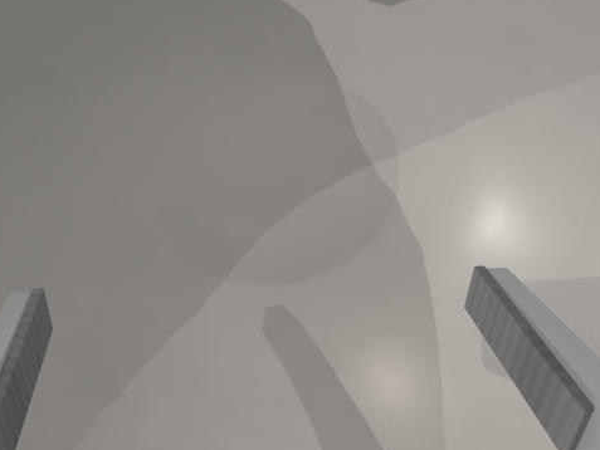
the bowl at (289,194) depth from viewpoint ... 0.171 meters
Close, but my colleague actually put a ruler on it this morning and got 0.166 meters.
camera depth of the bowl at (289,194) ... 0.166 meters
